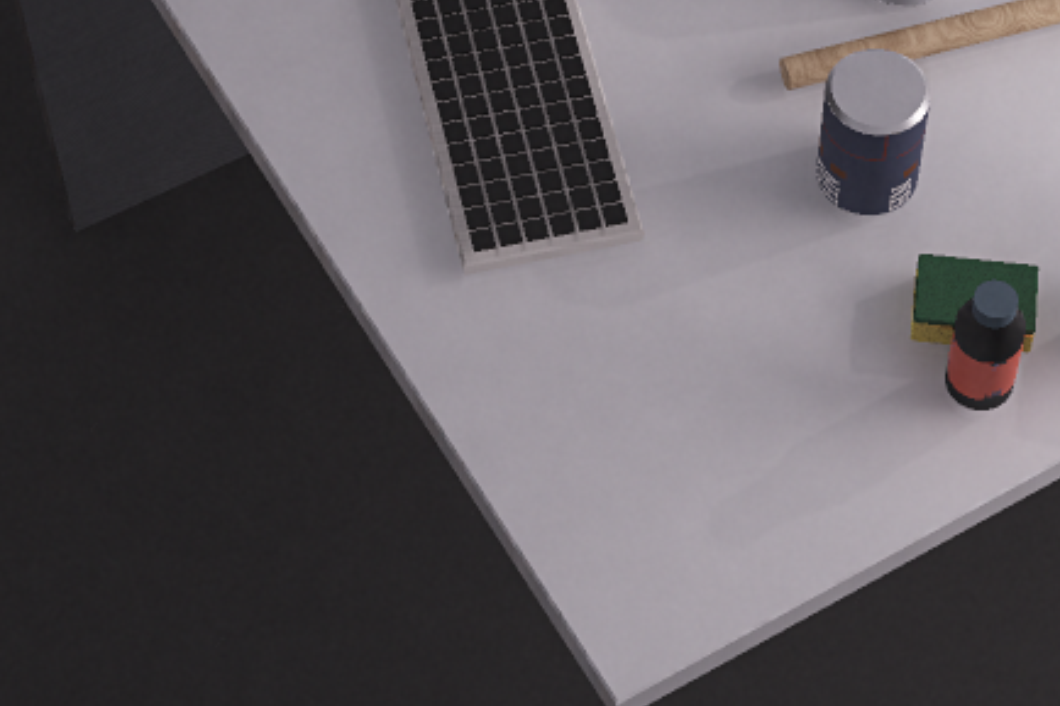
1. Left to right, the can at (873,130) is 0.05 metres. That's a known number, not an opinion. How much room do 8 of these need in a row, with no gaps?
0.4 metres
